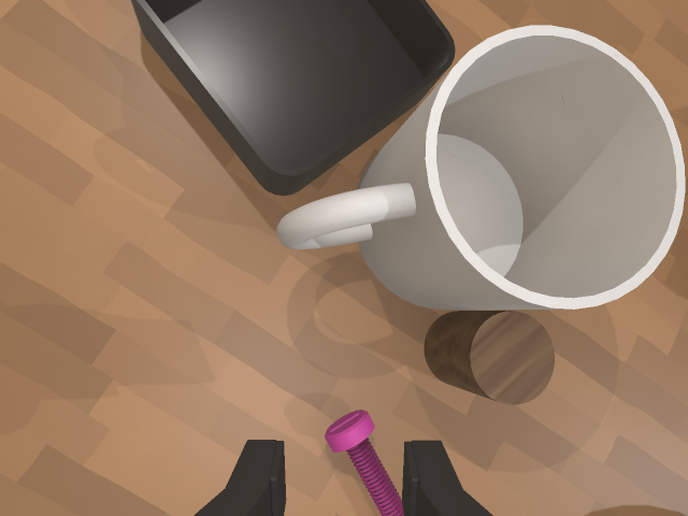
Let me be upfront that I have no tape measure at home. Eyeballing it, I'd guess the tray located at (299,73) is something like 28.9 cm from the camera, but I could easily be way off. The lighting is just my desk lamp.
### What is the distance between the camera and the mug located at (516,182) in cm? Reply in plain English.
The distance from the camera to the mug located at (516,182) is 22.2 cm.

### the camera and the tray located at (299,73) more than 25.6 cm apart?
no

